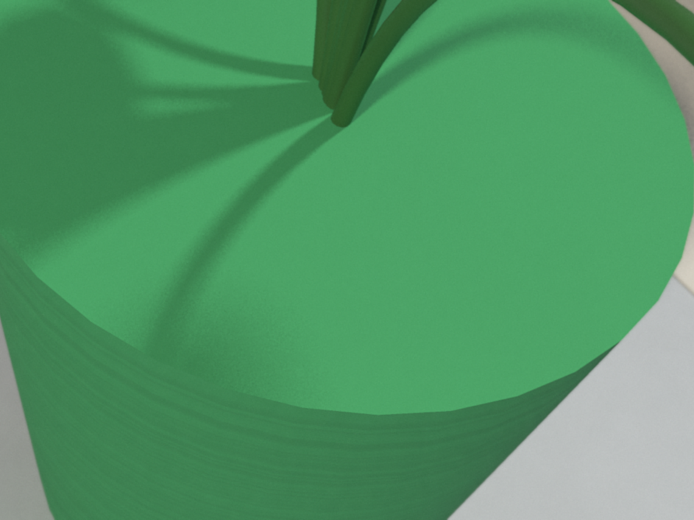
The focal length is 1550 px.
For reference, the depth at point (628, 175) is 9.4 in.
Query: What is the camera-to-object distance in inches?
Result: 9.4 in
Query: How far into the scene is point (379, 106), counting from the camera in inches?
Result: 9.4 in
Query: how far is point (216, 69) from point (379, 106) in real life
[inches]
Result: 1 in
